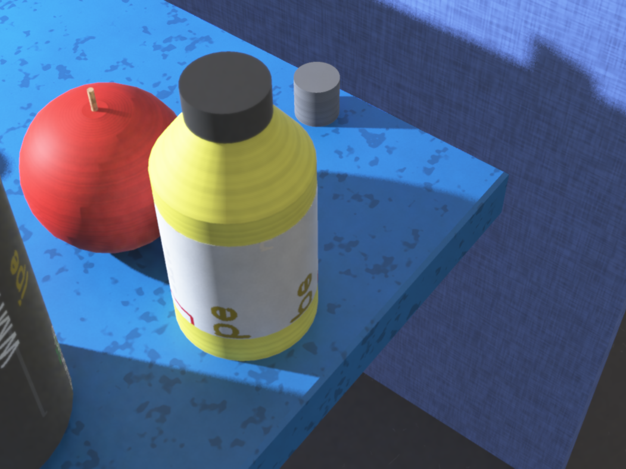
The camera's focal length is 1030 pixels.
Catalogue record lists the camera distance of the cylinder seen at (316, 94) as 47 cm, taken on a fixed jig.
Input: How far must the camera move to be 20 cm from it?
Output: 27 cm.
